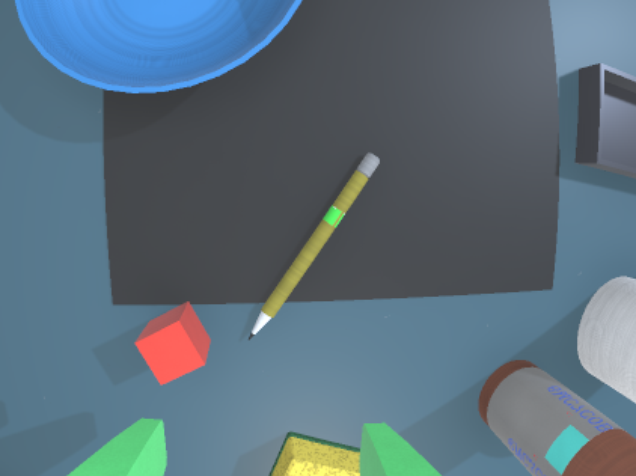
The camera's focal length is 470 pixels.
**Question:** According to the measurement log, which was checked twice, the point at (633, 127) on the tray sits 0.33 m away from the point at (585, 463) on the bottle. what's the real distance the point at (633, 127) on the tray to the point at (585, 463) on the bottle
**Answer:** 0.33 m.

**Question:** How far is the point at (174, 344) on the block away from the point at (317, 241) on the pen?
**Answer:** 0.131 m.

